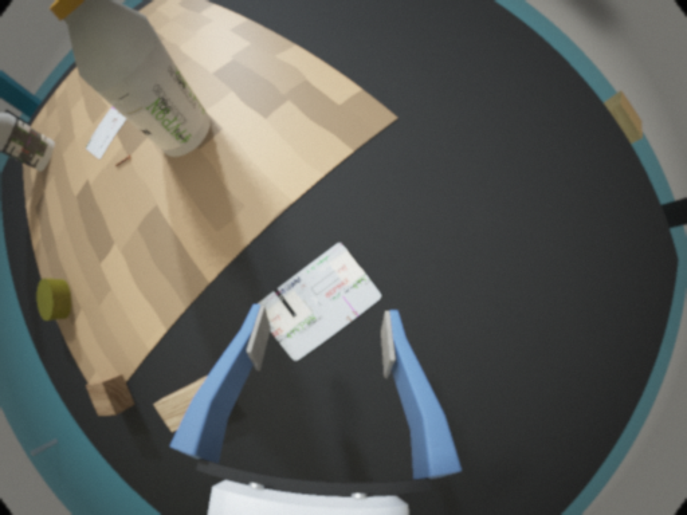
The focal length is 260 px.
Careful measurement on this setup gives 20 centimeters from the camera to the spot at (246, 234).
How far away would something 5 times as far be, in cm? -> 100
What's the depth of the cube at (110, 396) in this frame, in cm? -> 14.8
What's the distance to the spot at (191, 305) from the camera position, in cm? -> 19.2
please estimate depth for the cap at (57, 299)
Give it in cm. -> 15.7
